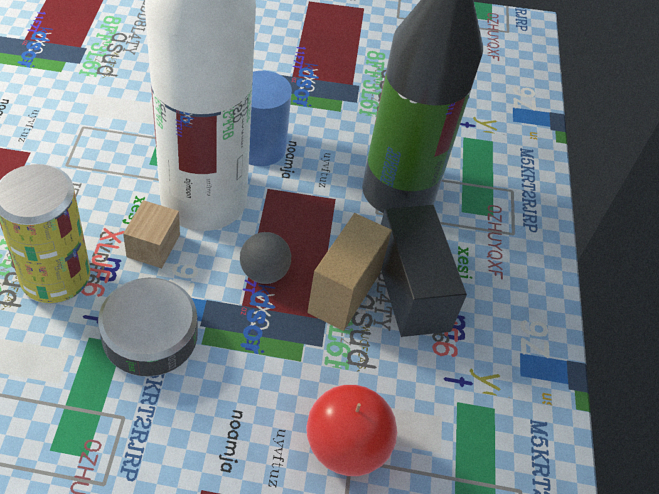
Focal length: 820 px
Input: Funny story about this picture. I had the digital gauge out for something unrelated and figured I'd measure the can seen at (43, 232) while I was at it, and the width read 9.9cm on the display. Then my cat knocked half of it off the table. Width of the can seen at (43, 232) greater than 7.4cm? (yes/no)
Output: Yes
